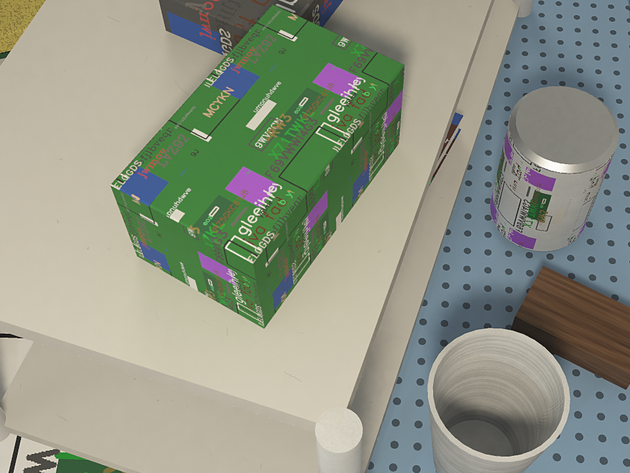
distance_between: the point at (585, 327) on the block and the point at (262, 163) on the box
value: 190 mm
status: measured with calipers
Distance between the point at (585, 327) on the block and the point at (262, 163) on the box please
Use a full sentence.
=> As the crow flies, the point at (585, 327) on the block to the point at (262, 163) on the box is 190 mm.
